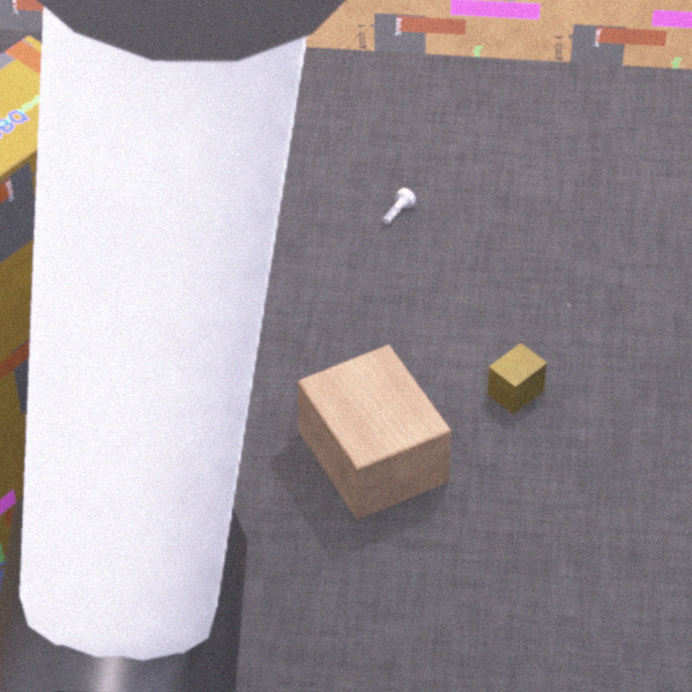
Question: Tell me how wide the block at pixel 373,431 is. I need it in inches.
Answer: 3 in

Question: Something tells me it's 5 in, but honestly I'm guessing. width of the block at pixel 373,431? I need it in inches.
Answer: 3 in

